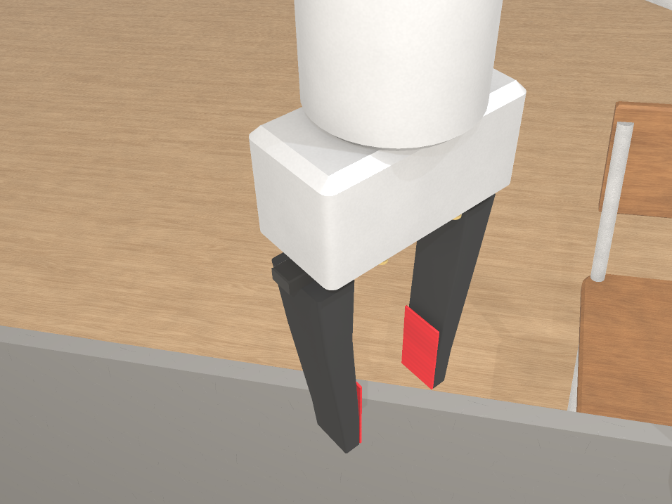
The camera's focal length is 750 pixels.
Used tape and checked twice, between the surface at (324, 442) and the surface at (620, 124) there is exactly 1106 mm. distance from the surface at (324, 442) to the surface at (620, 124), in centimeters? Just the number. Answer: 110.6
